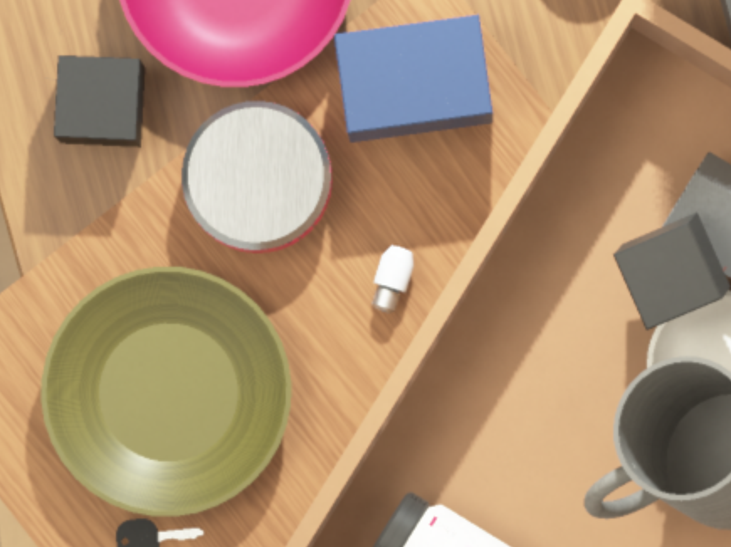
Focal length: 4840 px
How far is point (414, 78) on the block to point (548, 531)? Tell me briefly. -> Around 0.27 metres.
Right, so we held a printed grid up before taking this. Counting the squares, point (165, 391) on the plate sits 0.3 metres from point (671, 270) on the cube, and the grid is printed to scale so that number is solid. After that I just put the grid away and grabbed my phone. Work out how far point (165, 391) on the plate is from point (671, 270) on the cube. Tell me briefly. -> 0.3 metres
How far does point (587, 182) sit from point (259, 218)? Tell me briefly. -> Straight line: 0.19 metres.
